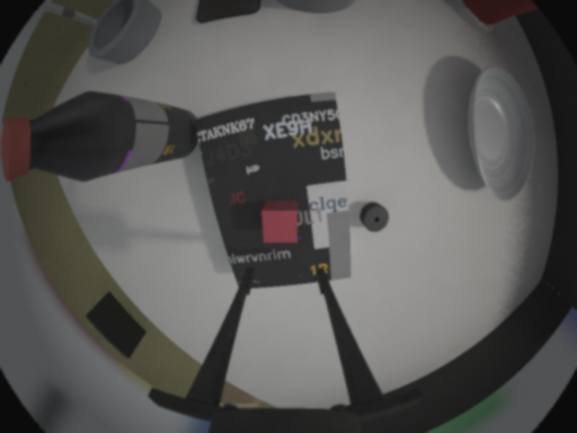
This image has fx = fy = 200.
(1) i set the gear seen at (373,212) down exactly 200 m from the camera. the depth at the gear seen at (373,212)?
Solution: Roughly 198 millimeters. The 200 m figure must have the wrong number or unit.
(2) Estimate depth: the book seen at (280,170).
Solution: roughly 171 millimeters
